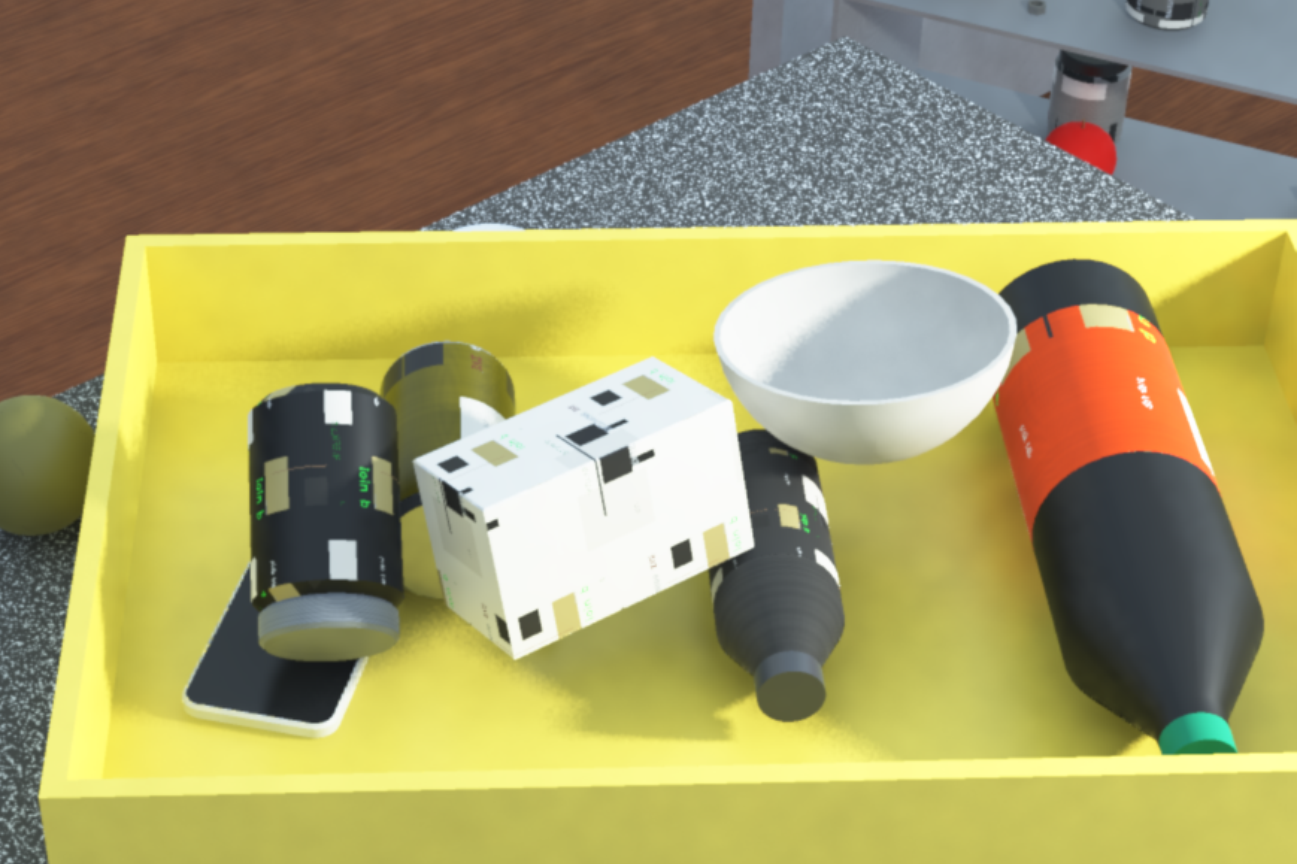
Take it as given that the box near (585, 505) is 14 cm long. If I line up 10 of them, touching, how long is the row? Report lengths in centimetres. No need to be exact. That comes to 140 cm.
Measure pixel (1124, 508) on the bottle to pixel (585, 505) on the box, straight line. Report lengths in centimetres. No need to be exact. Straight line: 23 cm.
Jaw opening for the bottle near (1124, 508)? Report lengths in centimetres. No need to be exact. 8 cm wide.
